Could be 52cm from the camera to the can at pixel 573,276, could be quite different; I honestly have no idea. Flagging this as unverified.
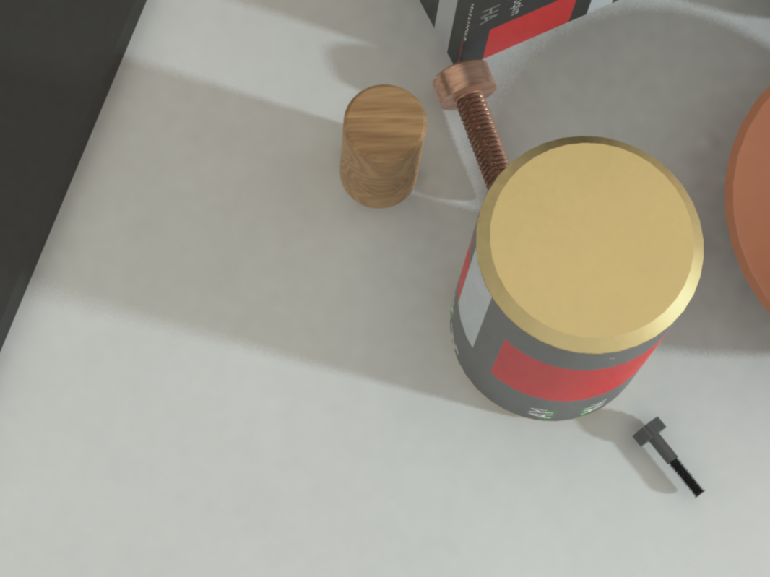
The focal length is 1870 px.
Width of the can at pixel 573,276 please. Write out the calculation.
Distance from the camera ≈ 60.3 cm
Endpoints: (478, 216), (662, 339)
Size in the image = √((662 - 478)² + (339 - 216)²) = 221 px
Real size = distance from the camera · size in the image / focal length = 60.3 · 221 / 1870 = 7.1 cm
